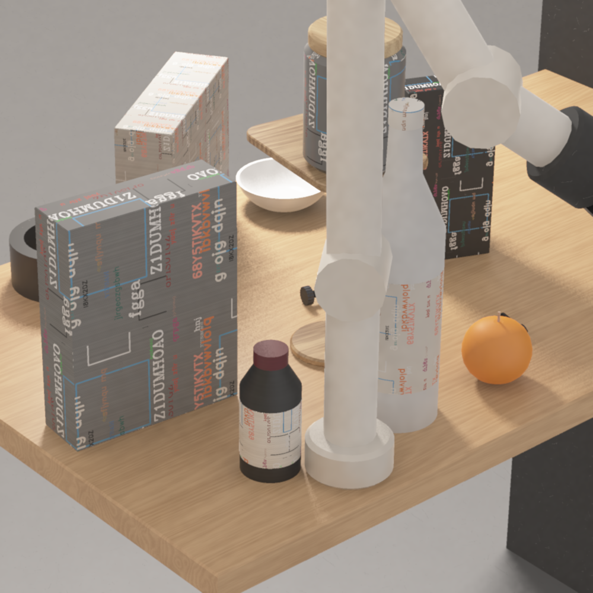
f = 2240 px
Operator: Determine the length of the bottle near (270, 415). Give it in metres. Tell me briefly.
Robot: Looks like 0.13 m.
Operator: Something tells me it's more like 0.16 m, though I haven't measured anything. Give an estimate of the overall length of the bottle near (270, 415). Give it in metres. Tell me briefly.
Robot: About 0.13 m.
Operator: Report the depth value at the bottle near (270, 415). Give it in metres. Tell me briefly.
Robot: Close to 1.89 m.
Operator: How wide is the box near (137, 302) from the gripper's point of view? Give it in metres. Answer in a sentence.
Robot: My estimate is 0.18 m.
